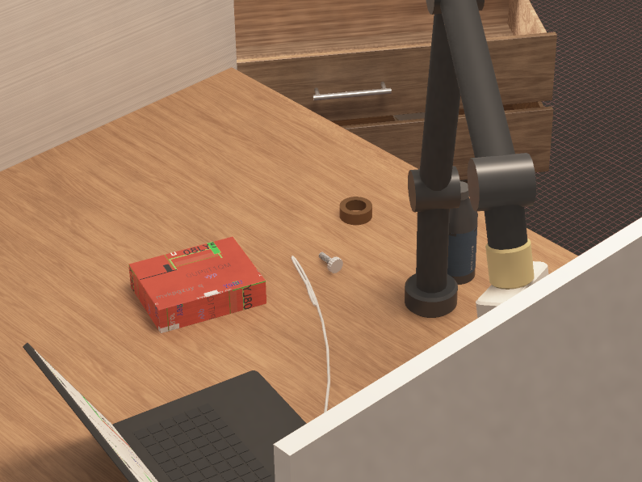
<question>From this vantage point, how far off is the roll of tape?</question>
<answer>2.72 m.</answer>
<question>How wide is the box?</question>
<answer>0.17 m.</answer>
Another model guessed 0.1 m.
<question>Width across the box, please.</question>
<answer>0.17 m.</answer>
